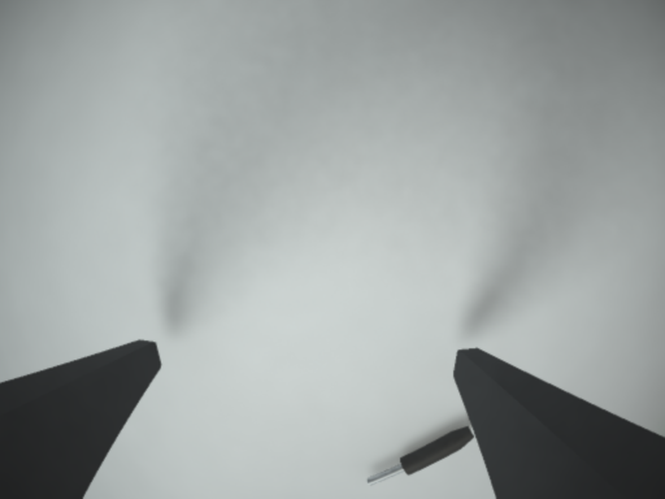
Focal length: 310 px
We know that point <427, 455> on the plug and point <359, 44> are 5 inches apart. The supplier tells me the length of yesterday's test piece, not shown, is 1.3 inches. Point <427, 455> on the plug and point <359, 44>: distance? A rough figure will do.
5 inches.

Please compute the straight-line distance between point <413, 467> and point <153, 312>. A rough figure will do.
4 inches.

